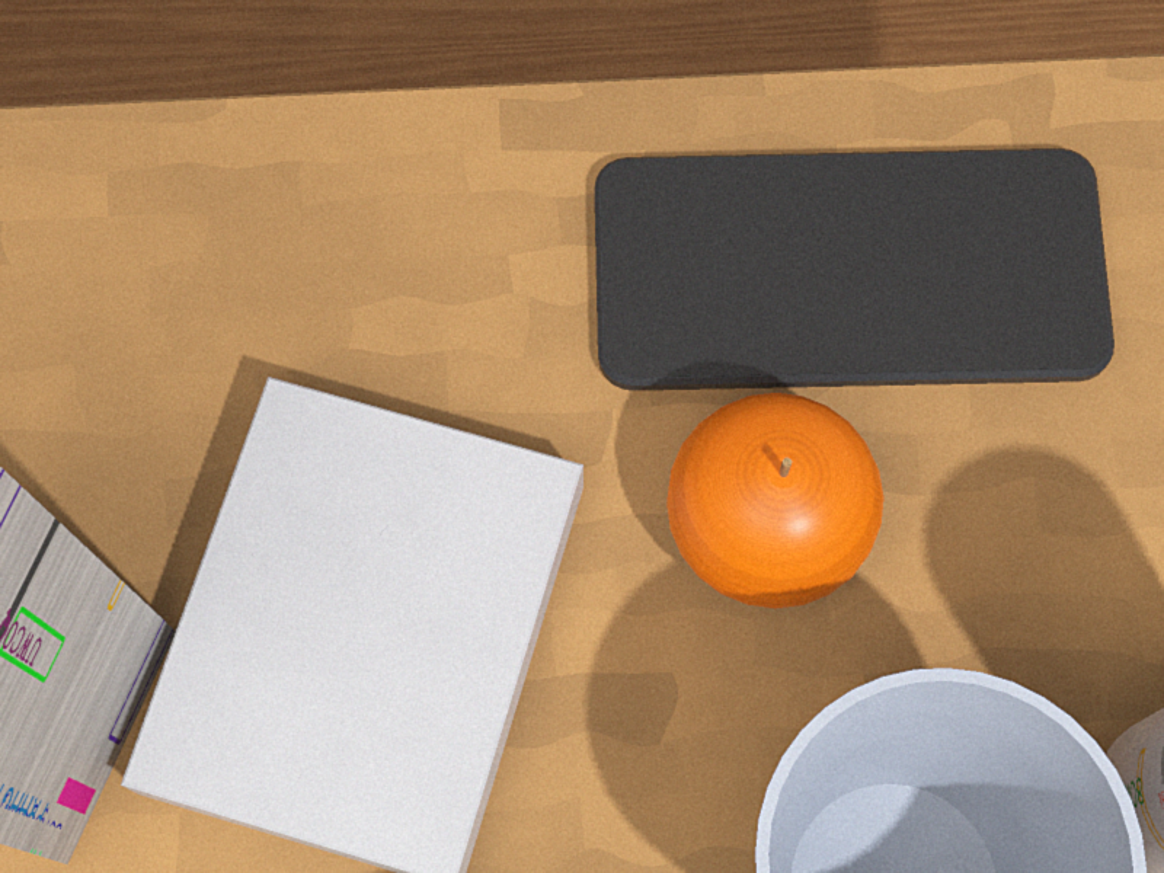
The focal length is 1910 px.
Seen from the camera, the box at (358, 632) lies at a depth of 53.1 cm.
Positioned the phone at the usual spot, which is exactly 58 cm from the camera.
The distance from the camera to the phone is 58 cm.
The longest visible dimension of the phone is 15.4 cm.
